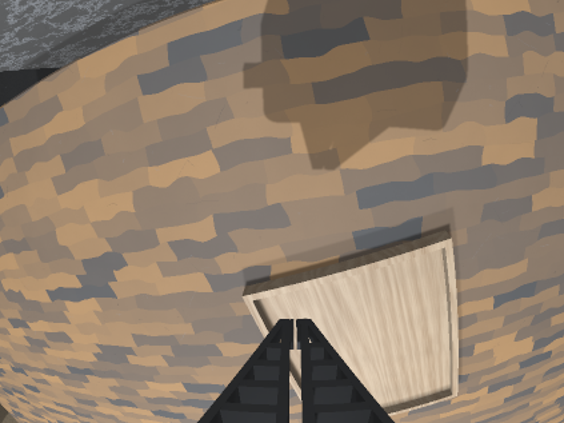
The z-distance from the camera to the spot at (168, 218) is 21 centimeters.
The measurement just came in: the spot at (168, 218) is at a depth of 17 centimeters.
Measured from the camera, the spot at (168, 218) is 17 centimeters away.
